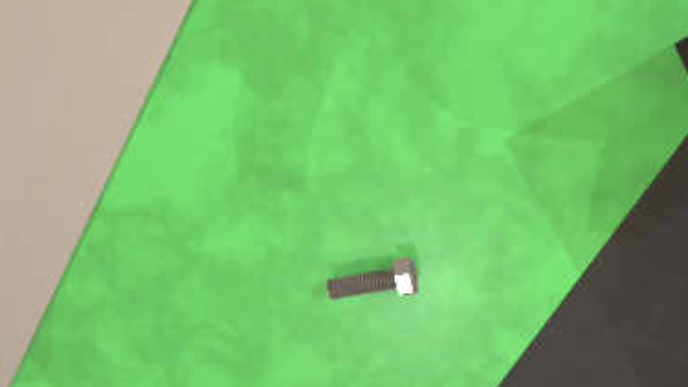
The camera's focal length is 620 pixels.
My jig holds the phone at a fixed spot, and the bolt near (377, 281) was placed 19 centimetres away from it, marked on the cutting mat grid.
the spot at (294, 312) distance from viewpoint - 20.7 centimetres.
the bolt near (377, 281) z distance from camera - 19 centimetres.
